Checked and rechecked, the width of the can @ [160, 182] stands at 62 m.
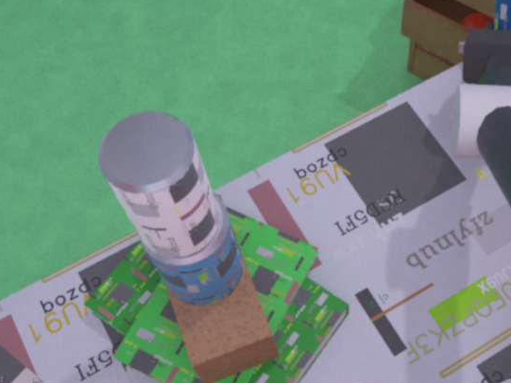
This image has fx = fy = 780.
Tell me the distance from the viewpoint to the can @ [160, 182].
around 525mm

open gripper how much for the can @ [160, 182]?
Roughly 62mm. The 62 m figure must have the wrong number or unit.

